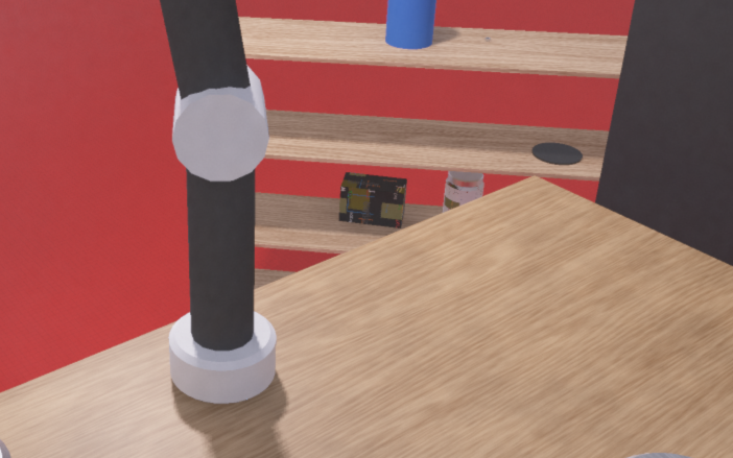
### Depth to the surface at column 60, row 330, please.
Somewhere near 217.4 cm.

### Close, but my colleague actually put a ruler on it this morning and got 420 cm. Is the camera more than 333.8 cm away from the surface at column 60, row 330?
Yes

